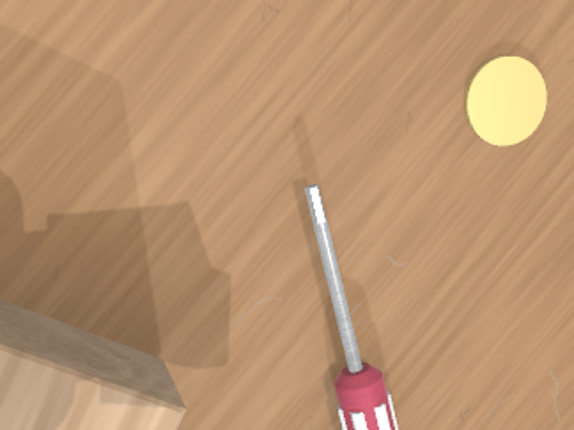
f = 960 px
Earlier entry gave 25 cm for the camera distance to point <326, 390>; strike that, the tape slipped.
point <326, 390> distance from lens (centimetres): 28
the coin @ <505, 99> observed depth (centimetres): 27
